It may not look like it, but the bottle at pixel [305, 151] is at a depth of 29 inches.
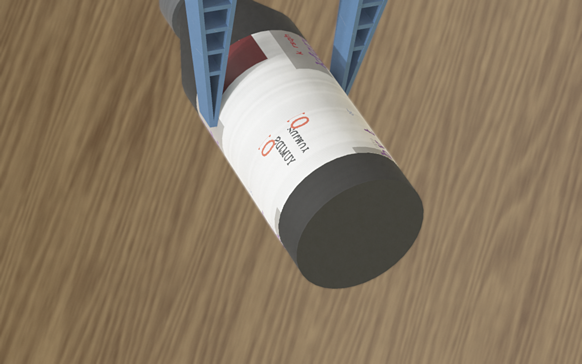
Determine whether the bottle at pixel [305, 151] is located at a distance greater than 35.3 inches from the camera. No.
